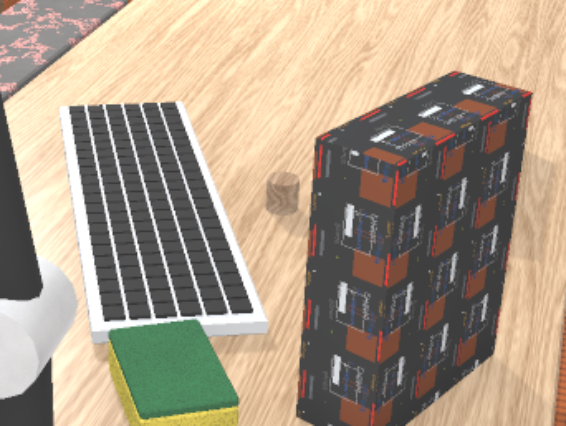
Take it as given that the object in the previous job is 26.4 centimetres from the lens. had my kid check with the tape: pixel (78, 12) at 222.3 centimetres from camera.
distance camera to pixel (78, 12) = 222.3 centimetres
